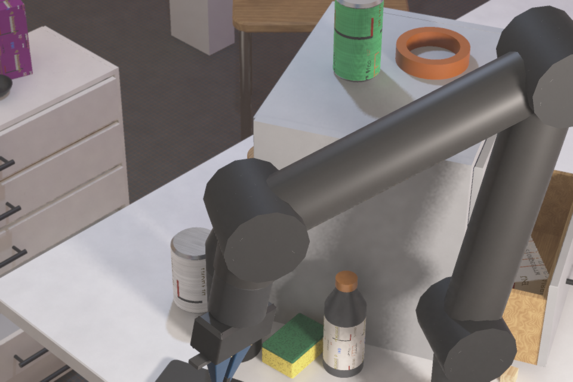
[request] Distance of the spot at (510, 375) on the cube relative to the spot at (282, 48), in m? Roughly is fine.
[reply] around 2.4 meters
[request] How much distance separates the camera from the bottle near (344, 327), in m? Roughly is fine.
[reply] around 1.9 meters
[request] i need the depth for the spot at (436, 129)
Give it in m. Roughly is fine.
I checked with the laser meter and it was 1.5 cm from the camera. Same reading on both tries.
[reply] I think there's been a mix-up: it looks like 1.5 meters, not 1.5 cm.
